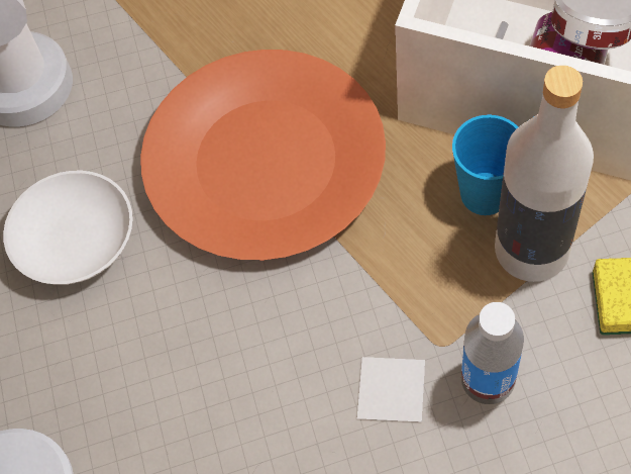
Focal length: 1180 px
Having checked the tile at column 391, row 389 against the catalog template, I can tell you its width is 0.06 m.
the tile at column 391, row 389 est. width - 0.06 m
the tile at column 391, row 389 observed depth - 1.13 m
